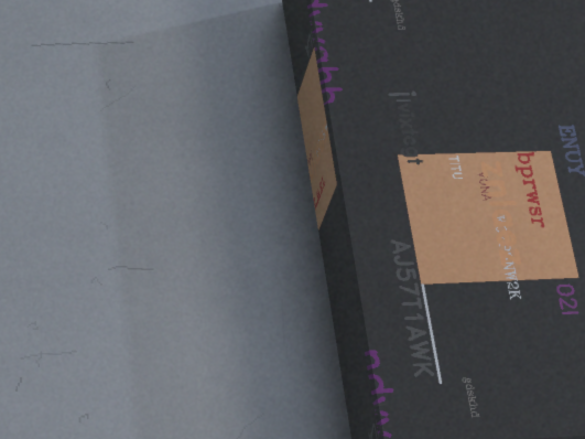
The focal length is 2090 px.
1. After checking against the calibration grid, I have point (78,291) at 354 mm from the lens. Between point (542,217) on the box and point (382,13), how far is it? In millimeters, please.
I get 47 mm.
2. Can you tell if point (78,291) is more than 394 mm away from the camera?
Nope.
